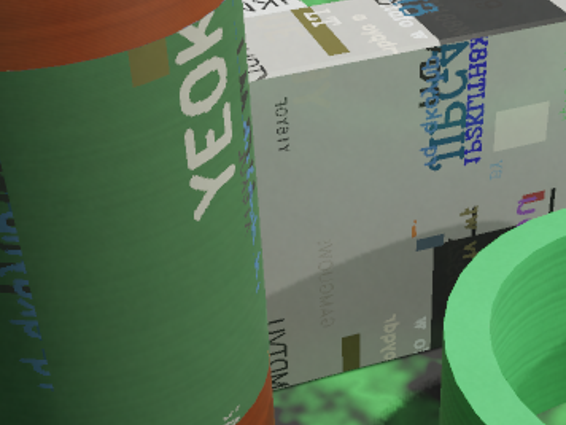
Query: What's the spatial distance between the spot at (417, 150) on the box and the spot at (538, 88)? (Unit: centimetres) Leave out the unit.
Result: 2.9
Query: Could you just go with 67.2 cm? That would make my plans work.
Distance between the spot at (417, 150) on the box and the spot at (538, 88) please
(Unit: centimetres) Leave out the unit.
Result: 2.9
